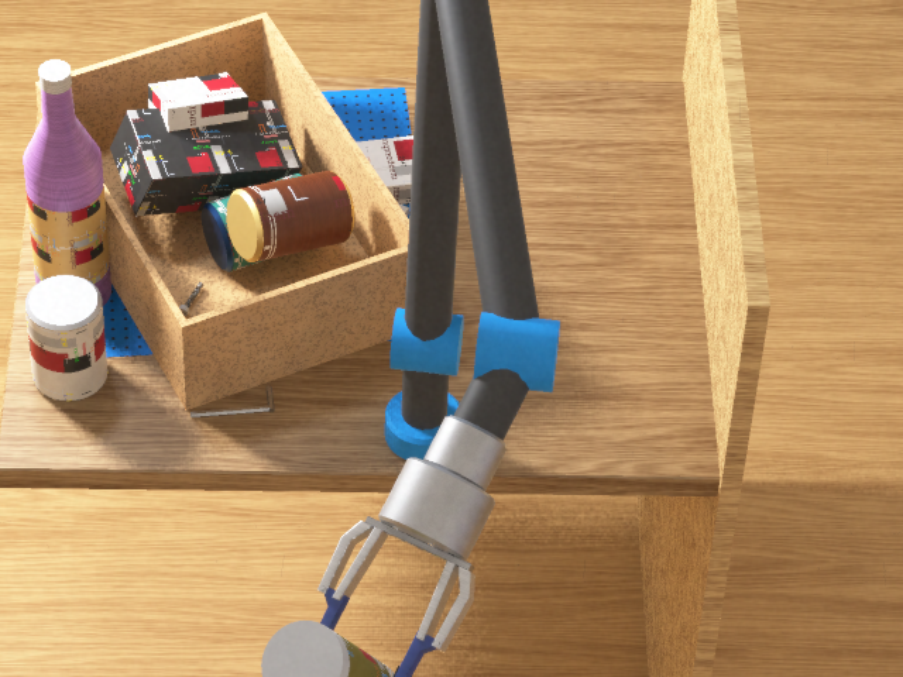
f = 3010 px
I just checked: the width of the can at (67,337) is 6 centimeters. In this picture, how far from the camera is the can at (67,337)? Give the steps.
True size ≈ 6.0 cm, as given
Opposite edges: (29, 341), (104, 335)
Size in pixels = √((104 - 29)² + (341 - 335)²) = 75 px
Depth = focal length · true size / size in pixels = 3010 · 6.0 / 75 = 240.8 cm
